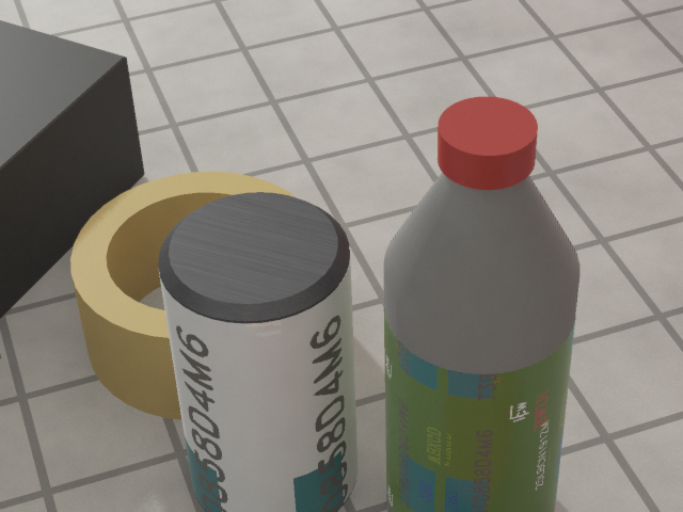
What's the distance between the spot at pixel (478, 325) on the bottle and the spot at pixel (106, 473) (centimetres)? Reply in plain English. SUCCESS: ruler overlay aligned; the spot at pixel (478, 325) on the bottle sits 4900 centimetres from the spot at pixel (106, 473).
It looks closer to 20 centimetres, so I'd double-check that 4900 centimetres.

